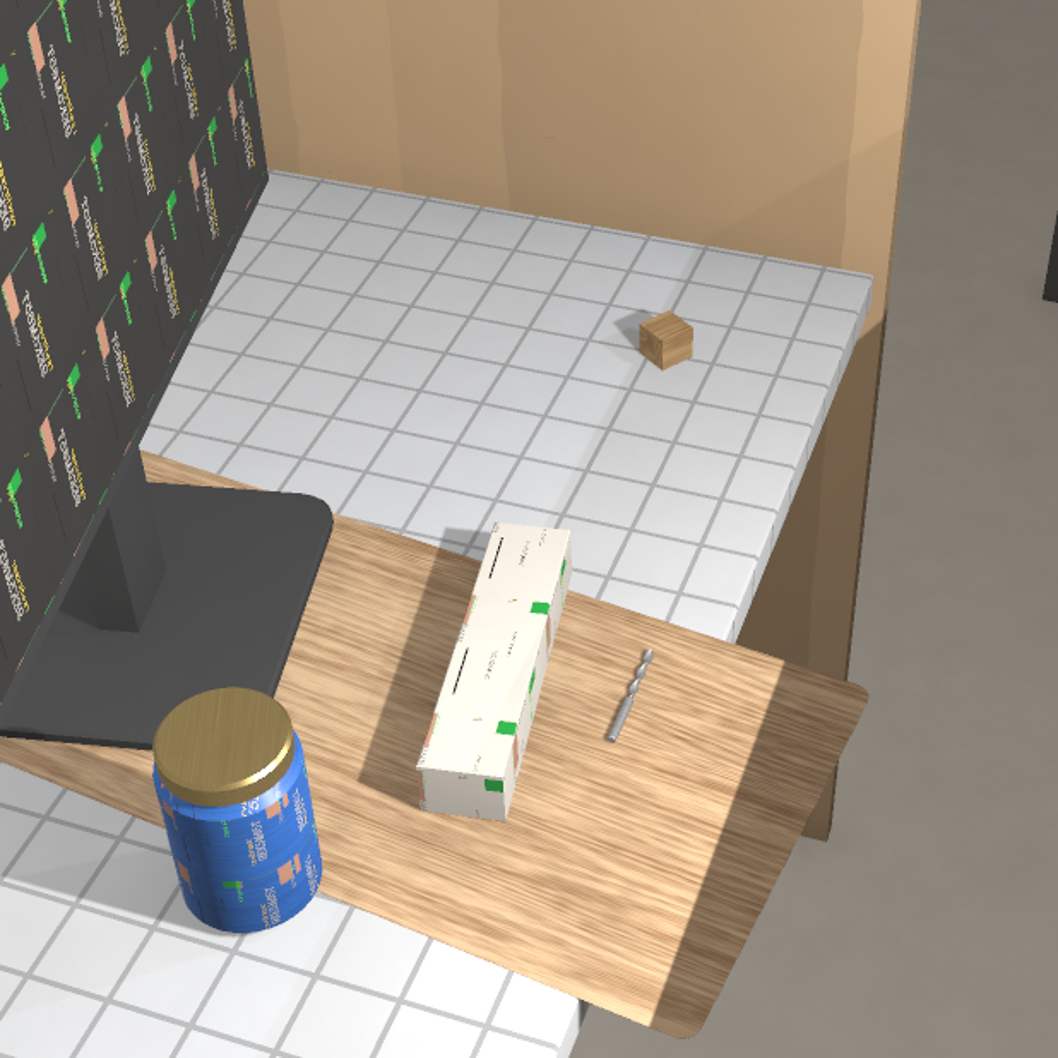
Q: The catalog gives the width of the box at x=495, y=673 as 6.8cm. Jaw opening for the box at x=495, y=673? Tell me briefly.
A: 6.8cm wide.
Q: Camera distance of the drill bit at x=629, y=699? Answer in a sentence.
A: The camera is 138.2cm from the drill bit at x=629, y=699.
